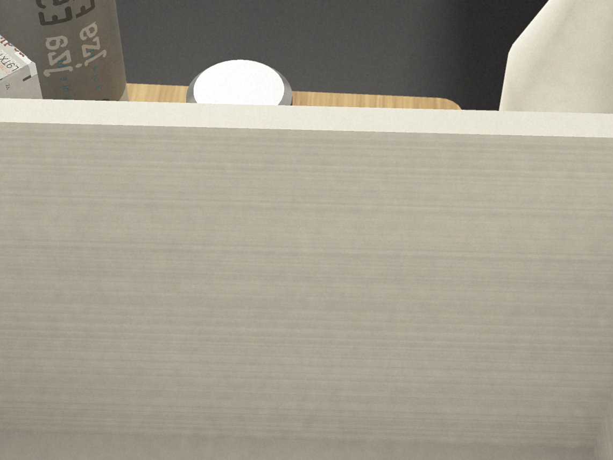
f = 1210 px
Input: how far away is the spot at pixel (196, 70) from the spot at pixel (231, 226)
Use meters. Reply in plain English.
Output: In the real scene, the spot at pixel (231, 226) and the spot at pixel (196, 70) are separated by 1.547 m, point to point.
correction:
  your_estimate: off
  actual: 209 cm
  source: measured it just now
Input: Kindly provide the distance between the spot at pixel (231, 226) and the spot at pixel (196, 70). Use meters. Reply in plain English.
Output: The vector from the spot at pixel (231, 226) to the spot at pixel (196, 70) has a length of 2.09 m.
